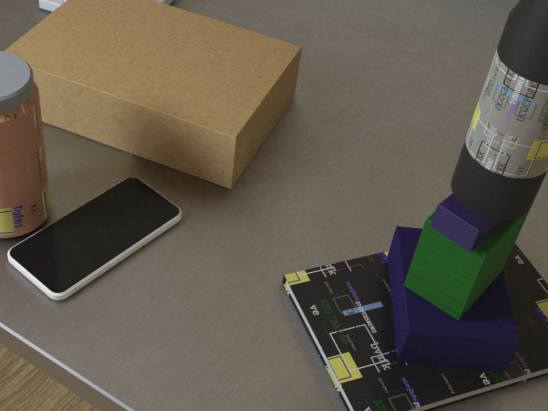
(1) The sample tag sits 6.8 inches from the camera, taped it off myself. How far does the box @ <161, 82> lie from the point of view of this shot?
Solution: I'd say 31.7 inches.
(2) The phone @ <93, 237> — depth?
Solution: The depth is 28.5 inches.
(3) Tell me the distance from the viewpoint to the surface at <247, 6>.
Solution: About 41.4 inches.
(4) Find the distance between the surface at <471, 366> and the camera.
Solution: 25.9 inches, roughly.
